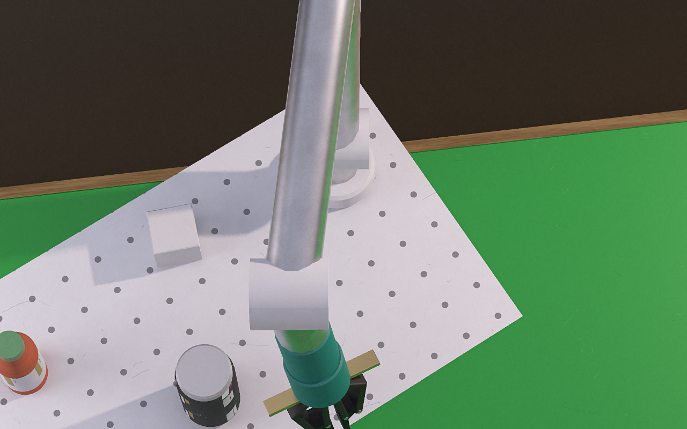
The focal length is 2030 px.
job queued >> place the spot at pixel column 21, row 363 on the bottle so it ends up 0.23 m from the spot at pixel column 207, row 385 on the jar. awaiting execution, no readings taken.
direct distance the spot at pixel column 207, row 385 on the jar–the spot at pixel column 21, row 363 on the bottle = 0.2 m
